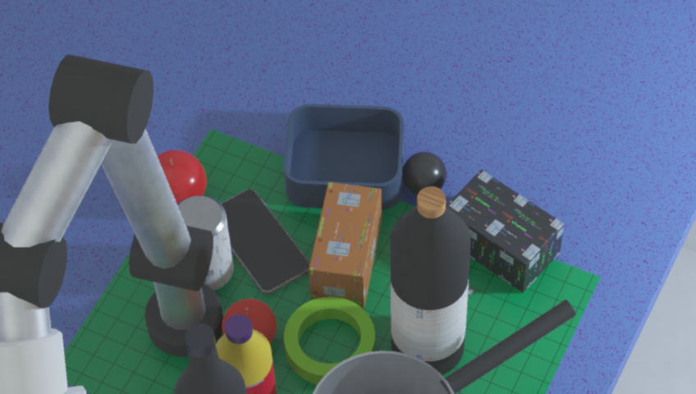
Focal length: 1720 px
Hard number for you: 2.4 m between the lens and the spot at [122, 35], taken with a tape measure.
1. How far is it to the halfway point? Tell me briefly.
That would be 1.2 m.
